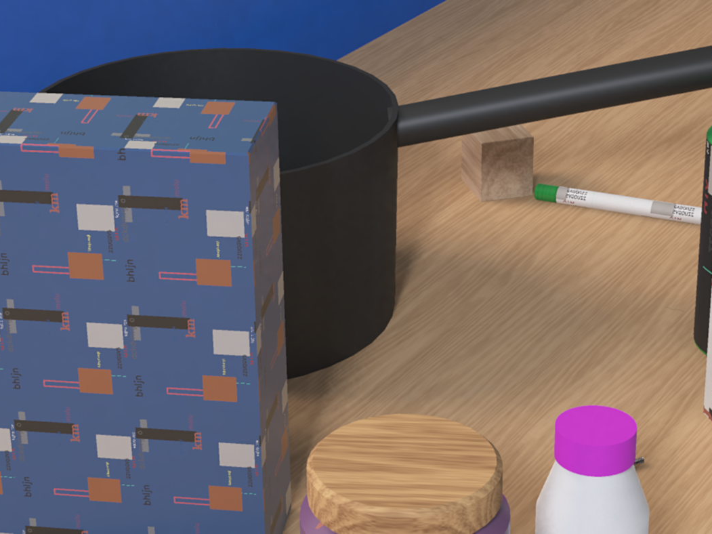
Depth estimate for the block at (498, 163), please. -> 46.8 inches.
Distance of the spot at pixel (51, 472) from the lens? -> 32.5 inches.
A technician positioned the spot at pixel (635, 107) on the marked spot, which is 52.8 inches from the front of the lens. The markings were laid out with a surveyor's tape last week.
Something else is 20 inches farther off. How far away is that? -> 72.8 inches.
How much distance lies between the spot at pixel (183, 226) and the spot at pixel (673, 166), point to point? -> 21.7 inches.
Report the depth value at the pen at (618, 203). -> 46.2 inches.
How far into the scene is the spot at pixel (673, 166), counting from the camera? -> 49 inches.
